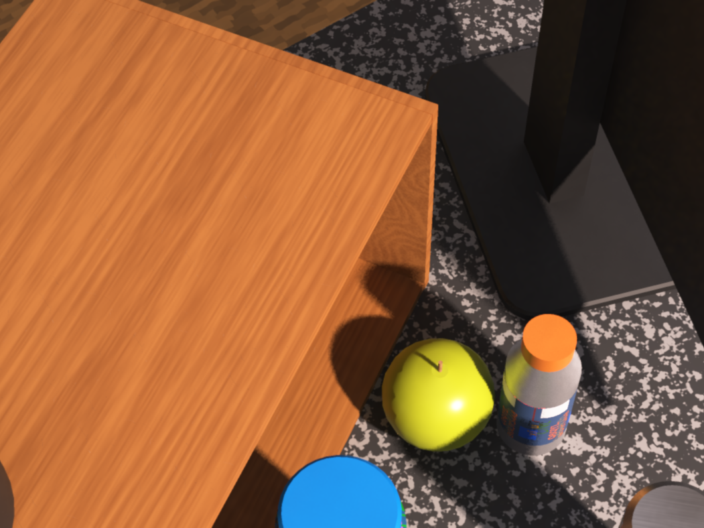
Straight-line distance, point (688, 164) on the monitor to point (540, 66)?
16.5 cm
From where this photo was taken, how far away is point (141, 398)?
65.4 cm
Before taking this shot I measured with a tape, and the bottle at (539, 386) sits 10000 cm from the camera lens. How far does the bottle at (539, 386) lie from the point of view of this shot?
It looks closer to 76.5 cm, so I'd double-check that 10000 cm.
